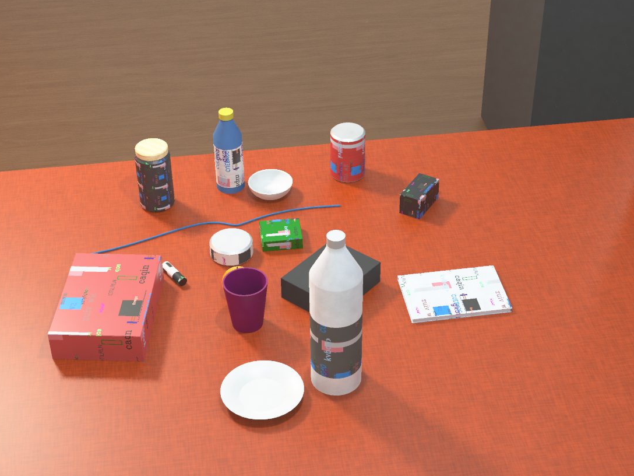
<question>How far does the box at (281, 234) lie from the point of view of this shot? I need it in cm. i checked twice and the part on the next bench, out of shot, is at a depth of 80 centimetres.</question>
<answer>Roughly 236 cm.</answer>
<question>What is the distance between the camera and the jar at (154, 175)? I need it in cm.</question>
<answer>Looks like 241 cm.</answer>
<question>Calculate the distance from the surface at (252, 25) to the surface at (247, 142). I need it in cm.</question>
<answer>Approximately 83 cm.</answer>
